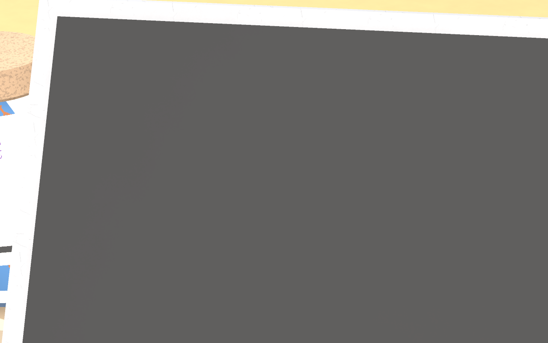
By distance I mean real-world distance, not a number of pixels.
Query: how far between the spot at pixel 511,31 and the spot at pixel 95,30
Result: ~17.3 cm.
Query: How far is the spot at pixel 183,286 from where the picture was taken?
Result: ~53.2 cm.
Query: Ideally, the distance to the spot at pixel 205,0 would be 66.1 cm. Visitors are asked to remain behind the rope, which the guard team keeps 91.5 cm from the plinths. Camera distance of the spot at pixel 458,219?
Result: ~52 cm.
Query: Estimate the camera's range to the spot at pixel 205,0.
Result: ~315.6 cm.
